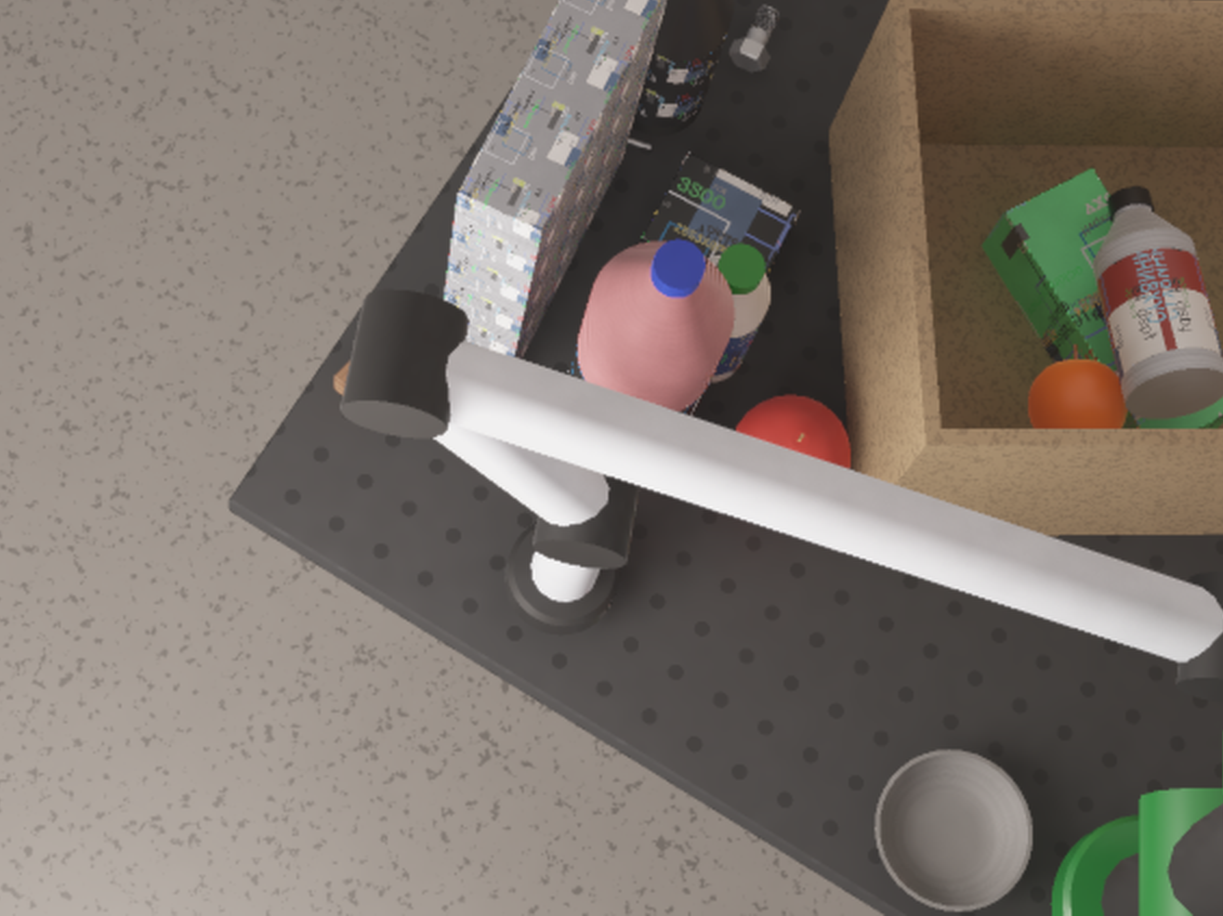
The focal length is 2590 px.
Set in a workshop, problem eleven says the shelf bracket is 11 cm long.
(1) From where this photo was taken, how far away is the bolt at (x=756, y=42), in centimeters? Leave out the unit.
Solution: 185
